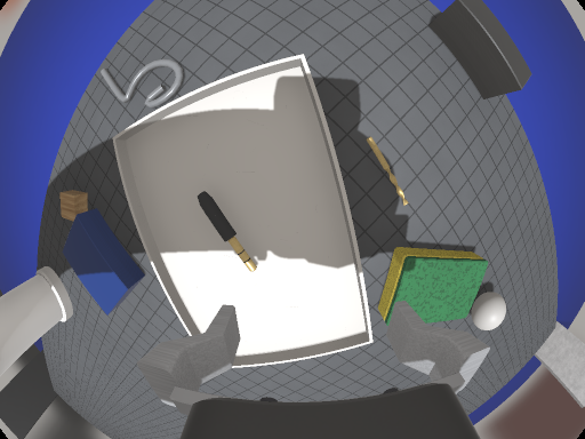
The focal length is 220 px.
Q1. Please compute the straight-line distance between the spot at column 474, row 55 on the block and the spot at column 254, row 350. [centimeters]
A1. 33 centimetres

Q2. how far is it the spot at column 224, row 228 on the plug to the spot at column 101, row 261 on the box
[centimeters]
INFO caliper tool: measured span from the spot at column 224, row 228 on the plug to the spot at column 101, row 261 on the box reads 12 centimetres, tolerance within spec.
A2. 12 centimetres

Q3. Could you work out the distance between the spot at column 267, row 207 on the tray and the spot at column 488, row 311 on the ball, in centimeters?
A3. 23 centimetres

